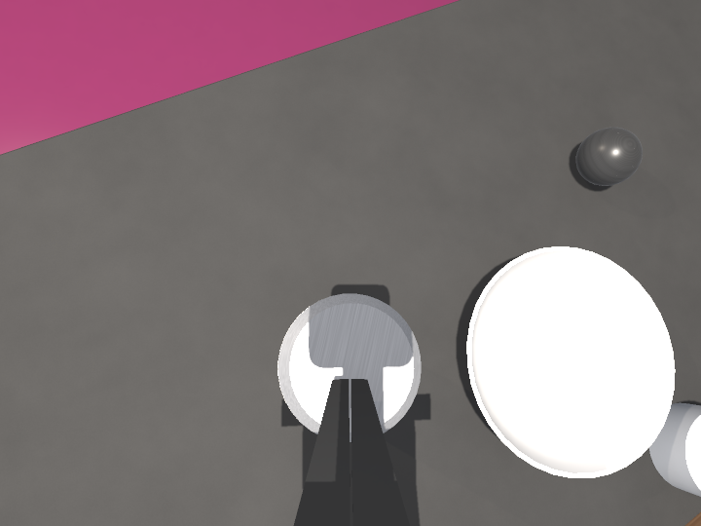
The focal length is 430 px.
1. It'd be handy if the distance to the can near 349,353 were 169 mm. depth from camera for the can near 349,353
approximately 153 mm
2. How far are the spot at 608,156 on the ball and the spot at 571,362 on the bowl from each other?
approximately 148 mm
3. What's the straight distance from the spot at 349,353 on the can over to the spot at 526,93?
approximately 293 mm
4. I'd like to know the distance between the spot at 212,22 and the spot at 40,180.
approximately 1068 mm
